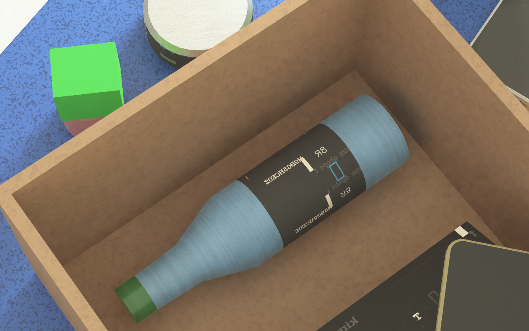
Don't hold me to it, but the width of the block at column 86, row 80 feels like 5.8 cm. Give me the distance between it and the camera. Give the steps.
Real span ≈ 4.9 cm
Edges: (52, 85), (121, 78)
Span in pixels = √((121 - 52)² + (85 - 78)²) = 69 px
Focal length ≈ 1250 px
Depth = focal length × real span / span in pixels = 1250 × 4.9 / 69 = 88.8 cm
